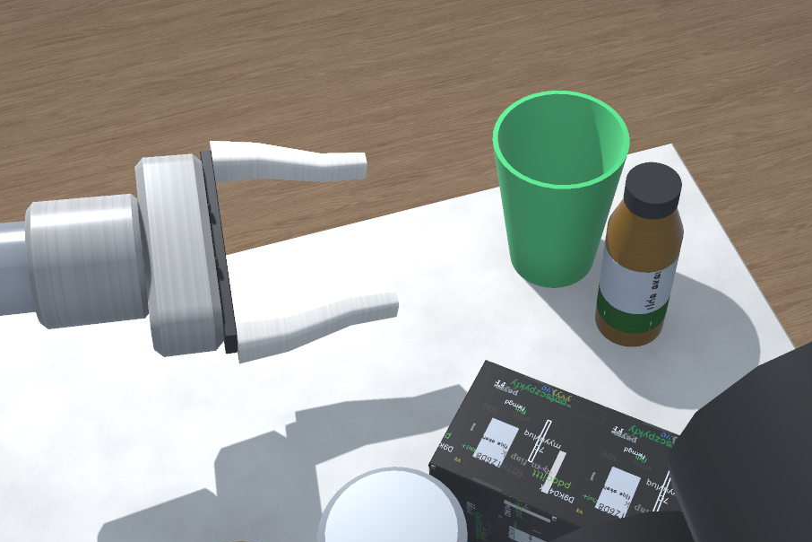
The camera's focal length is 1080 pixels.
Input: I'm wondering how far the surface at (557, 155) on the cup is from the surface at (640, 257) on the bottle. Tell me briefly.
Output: ~11.5 cm
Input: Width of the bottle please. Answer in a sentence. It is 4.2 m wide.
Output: Roughly 4.2 cm. The 4.2 m figure must have the wrong number or unit.
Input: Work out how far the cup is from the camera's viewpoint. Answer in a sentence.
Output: I'd say 68.7 cm.
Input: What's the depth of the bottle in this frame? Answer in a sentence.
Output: The bottle sits about 60.1 cm away.
